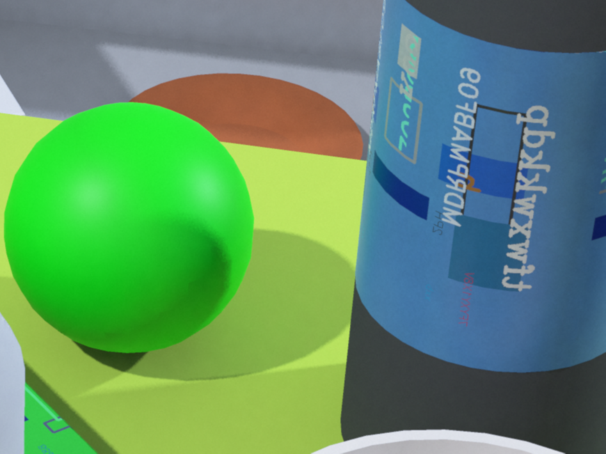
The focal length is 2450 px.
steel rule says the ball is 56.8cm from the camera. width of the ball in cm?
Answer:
about 6 centimetres
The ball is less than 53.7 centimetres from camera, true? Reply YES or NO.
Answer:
NO
